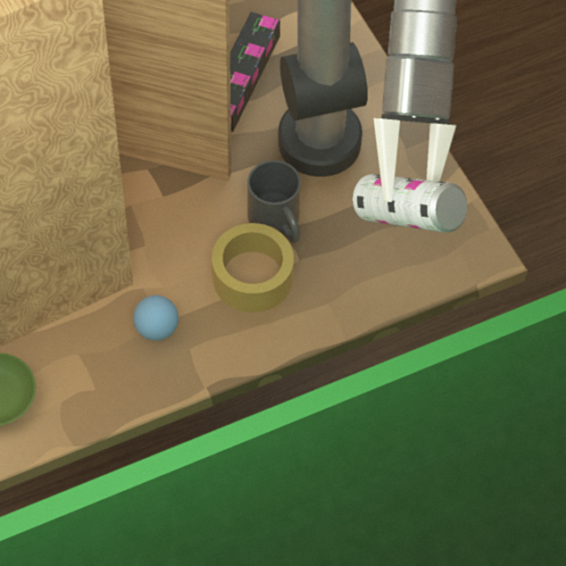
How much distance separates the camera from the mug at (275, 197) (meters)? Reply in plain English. I'd say 2.18 meters.
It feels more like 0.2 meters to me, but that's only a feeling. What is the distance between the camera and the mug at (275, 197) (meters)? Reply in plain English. 2.18 meters from the camera.
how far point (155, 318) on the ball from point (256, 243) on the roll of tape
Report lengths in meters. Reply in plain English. roughly 0.18 meters
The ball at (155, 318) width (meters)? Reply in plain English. 0.06 meters, roughly.
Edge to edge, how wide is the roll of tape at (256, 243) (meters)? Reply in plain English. Just about 0.1 meters.
